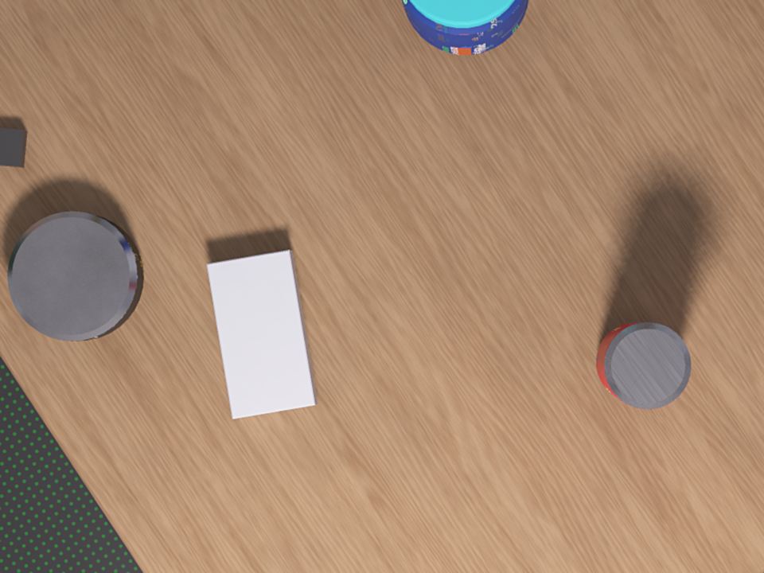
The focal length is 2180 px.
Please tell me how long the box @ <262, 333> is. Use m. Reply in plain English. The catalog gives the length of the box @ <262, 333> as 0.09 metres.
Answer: The true length of the box @ <262, 333>, not its pixel size, is 0.09 metres.
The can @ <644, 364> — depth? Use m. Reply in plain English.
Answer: The can @ <644, 364> is at a depth of 1.16 metres.
